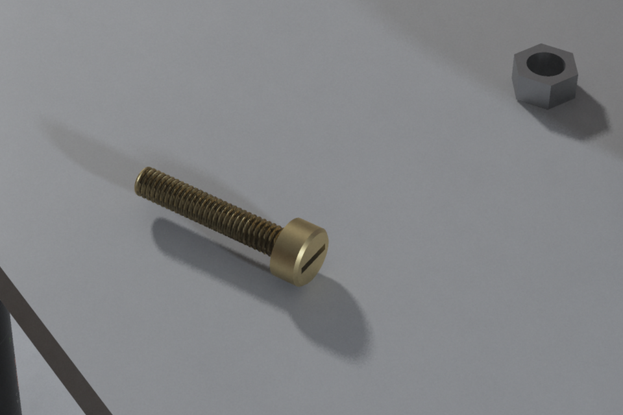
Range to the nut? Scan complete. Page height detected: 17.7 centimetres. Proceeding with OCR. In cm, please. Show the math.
Real size ≈ 1.7 cm
Edges: (512, 72), (577, 80)
Apparent size = √((577 − 512)² + (80 − 72)²) = 65 px
Focal length ≈ 1950 px
Depth = focal length × real size / apparent size = 1950 × 1.7 / 65 = 51.0 cm
